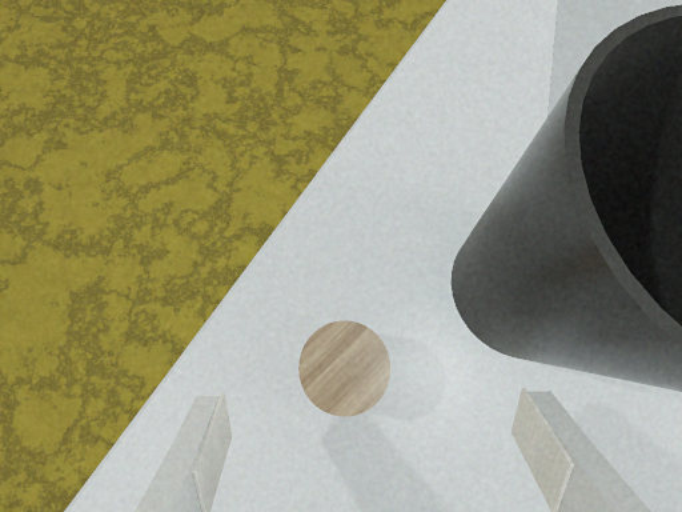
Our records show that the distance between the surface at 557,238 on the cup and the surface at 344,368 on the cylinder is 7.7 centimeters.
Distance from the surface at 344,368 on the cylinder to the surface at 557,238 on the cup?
7.7 centimeters
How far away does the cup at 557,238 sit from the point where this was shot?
7.8 centimeters
